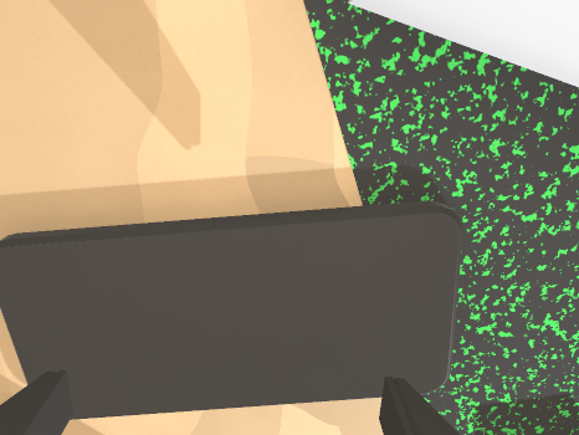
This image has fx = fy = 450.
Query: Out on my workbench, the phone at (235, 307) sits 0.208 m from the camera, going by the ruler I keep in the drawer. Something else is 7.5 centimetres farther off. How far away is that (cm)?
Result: 28.3 centimetres
